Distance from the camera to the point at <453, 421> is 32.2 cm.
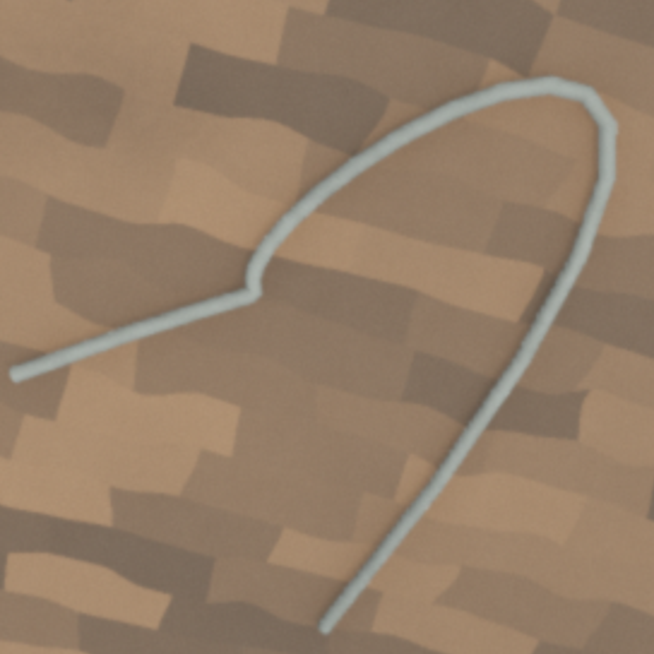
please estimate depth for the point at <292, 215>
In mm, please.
Approximately 299 mm
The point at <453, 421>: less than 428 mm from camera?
Yes
